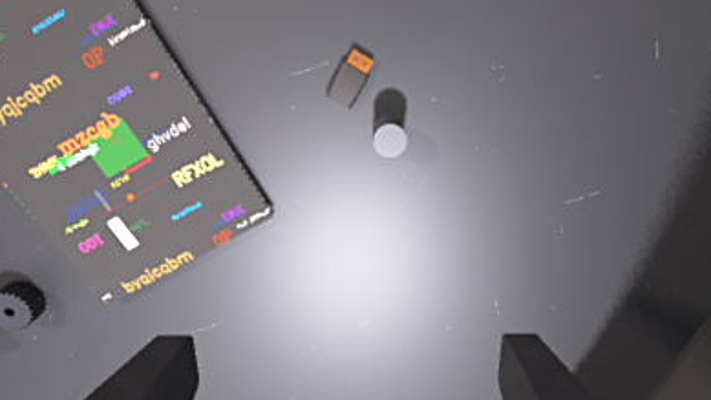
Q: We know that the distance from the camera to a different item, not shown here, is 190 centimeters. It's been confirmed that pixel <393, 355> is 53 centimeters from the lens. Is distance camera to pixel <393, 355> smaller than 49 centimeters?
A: No.
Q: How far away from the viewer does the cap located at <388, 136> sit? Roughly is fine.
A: Around 42 centimeters.
